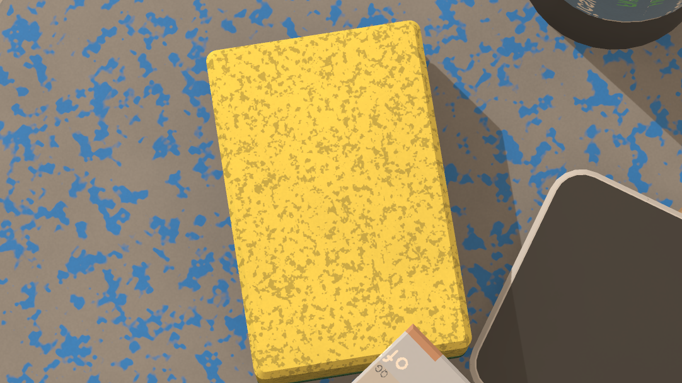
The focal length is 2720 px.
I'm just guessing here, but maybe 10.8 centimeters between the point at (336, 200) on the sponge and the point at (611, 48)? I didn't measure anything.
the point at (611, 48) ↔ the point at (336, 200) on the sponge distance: 10.5 centimeters
